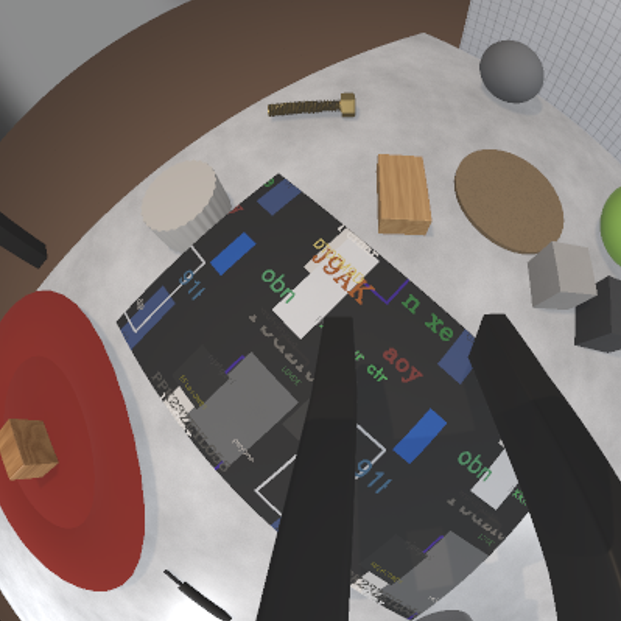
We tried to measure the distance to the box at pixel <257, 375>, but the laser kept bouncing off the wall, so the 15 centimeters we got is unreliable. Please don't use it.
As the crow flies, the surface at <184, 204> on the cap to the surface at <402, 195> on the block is 13.3 centimeters.
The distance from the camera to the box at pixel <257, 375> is 13.9 centimeters.
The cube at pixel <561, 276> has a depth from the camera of 12.6 centimeters.
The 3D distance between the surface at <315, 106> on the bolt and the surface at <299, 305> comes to 17 centimeters.
